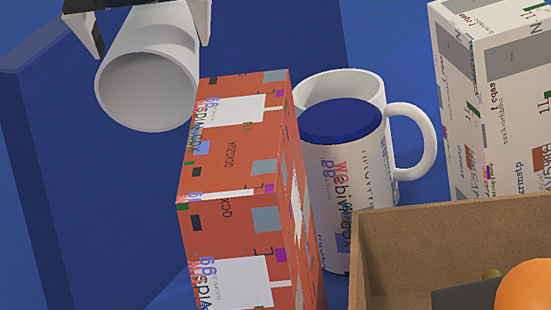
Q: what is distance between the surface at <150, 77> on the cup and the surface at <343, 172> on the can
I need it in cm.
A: Around 16.2 centimetres
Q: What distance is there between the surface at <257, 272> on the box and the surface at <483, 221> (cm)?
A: Around 25.4 centimetres
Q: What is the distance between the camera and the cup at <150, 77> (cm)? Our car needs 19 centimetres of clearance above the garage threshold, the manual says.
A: Around 138.3 centimetres
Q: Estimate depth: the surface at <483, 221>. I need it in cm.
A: Around 132.9 centimetres
